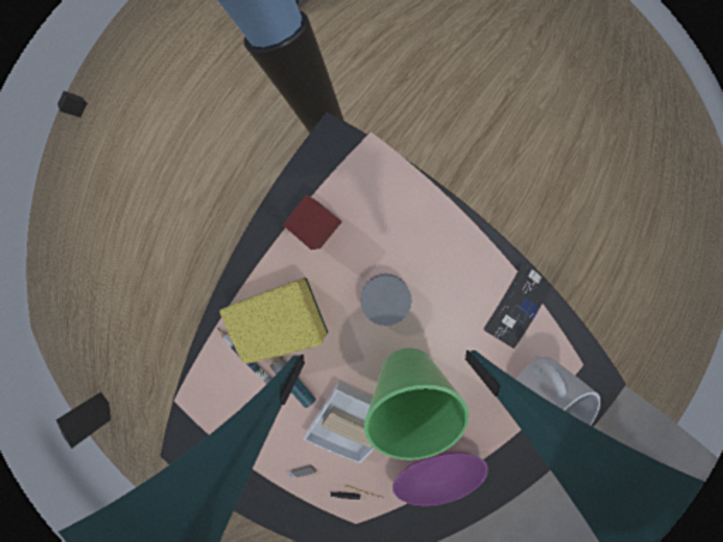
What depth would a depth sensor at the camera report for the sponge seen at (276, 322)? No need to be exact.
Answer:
Approx. 0.23 meters.
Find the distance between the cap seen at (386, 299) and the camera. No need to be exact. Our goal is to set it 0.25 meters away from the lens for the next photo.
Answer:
Approx. 0.23 meters.
